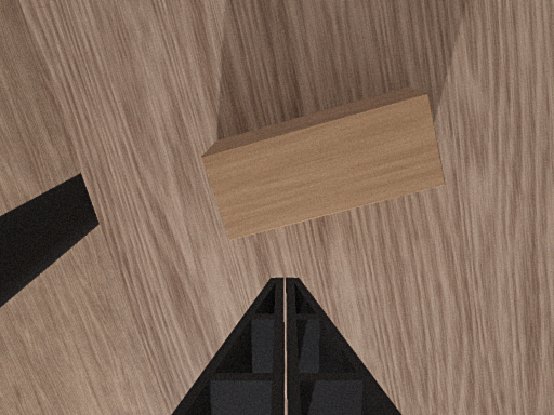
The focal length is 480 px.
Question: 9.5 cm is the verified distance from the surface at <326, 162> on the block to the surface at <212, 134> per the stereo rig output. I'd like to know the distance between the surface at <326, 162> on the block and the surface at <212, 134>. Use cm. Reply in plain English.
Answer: I'll go with the given 9.5 cm.

